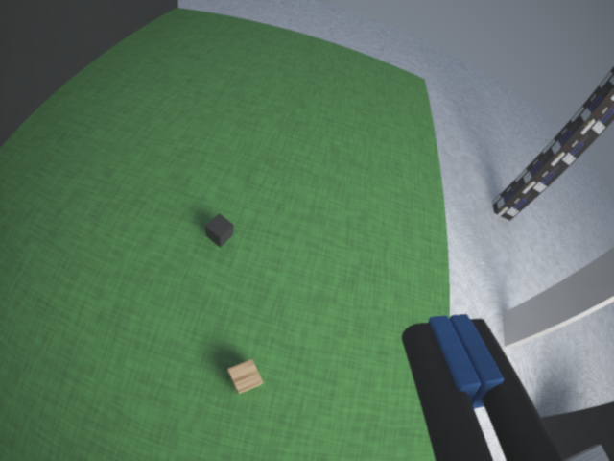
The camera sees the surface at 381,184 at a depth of 23.8 in.
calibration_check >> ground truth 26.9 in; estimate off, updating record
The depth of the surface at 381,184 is 26.9 in.
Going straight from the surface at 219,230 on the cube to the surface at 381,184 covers 14.9 in.
